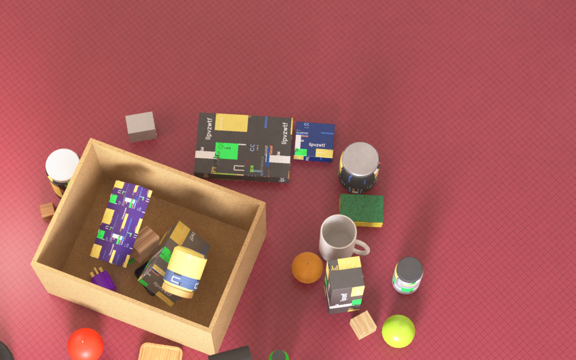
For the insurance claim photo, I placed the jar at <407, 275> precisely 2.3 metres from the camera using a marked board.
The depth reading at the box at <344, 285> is 2.21 metres.
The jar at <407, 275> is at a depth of 2.3 metres.
